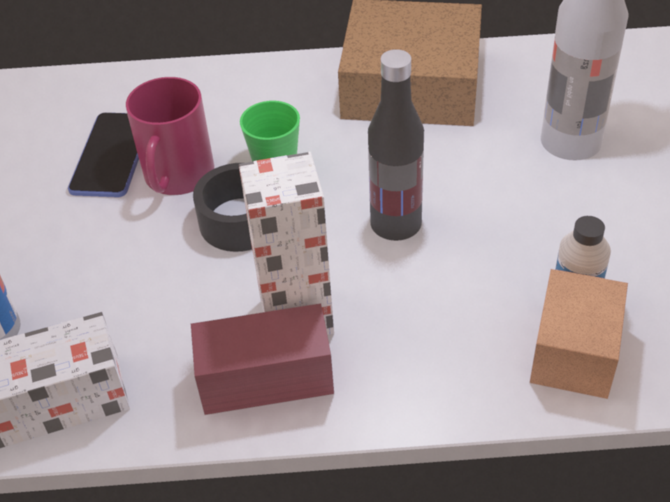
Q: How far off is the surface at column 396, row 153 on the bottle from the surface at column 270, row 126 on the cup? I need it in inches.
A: approx 9.1 inches
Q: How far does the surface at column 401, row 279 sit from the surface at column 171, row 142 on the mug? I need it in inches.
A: It comes to 12.1 inches.
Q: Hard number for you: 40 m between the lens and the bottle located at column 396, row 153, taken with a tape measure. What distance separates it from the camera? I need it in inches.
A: That 40 m doesn't fit this picture. I'd estimate 40 inches.
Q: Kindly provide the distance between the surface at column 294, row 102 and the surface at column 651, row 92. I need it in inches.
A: roughly 18.4 inches
